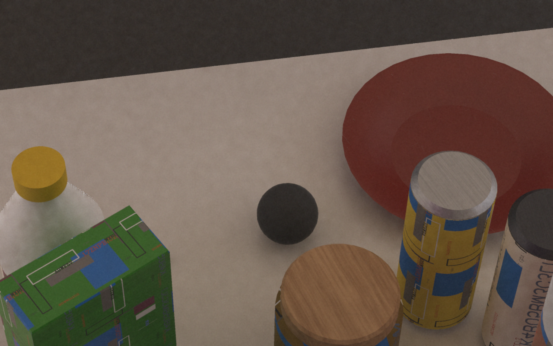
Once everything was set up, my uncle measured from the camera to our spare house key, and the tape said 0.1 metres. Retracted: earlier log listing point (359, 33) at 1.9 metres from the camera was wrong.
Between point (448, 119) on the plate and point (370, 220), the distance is 0.11 metres.
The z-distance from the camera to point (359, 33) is 1.65 metres.
